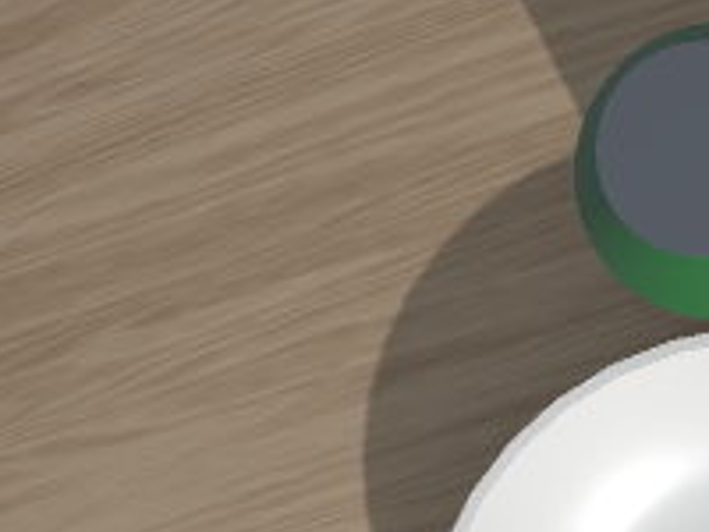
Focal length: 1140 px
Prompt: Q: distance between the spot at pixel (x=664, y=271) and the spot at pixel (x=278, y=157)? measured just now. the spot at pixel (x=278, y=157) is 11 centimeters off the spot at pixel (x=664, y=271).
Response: 11 centimeters

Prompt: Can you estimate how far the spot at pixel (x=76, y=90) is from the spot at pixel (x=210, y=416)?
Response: Roughly 6.8 centimeters

